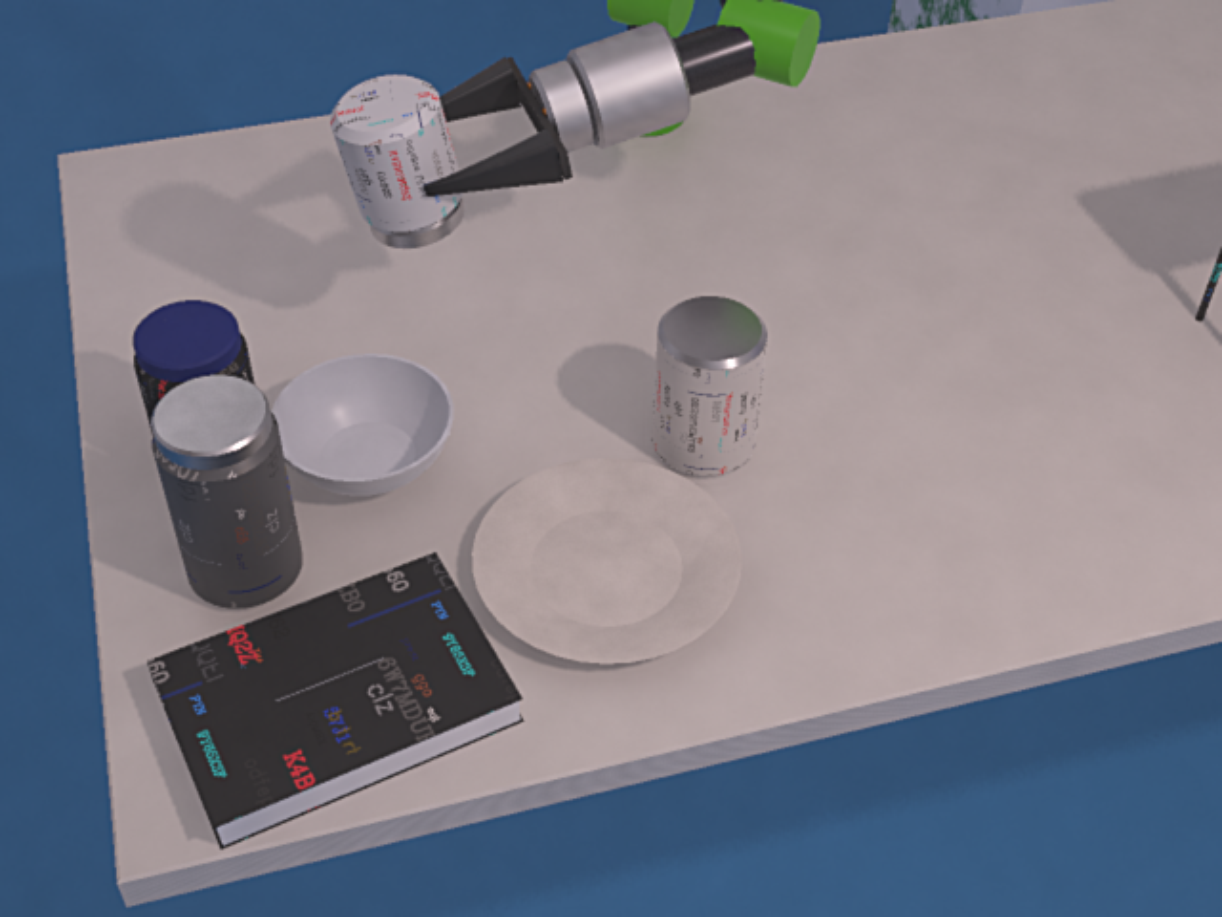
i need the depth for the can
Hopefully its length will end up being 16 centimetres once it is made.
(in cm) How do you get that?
True size ≈ 12.5 cm
Endpoints: (704, 475), (714, 296)
Size in the image = sqrt((714 - 704)^2 + (475 - 296)^2) = 179 px
Focal length ≈ 1580 px
Depth = focal length * true size / size in the image = 1580 * 12.5 / 179 = 110.3 cm
